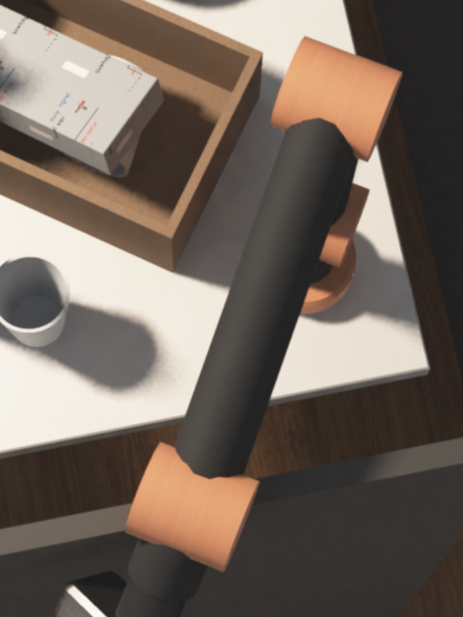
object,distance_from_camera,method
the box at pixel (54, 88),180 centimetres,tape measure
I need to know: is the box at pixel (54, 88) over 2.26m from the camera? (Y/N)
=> N
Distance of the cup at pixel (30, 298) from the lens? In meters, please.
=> approx. 1.86m
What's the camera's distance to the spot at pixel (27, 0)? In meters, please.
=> approx. 1.92m
